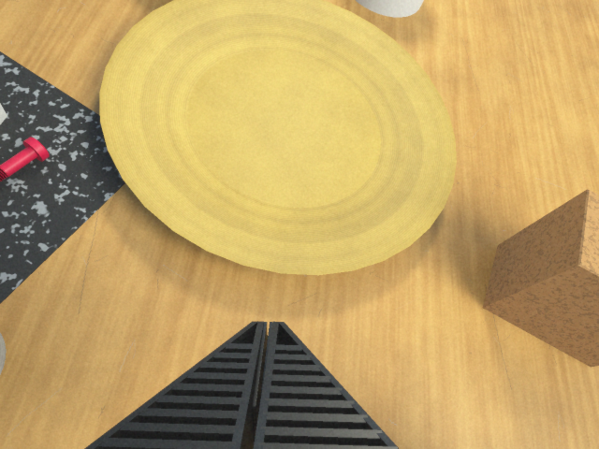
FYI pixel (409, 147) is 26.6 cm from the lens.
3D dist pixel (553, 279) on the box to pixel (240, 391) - 17.1 cm
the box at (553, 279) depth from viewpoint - 19.1 cm
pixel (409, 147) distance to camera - 26.6 cm
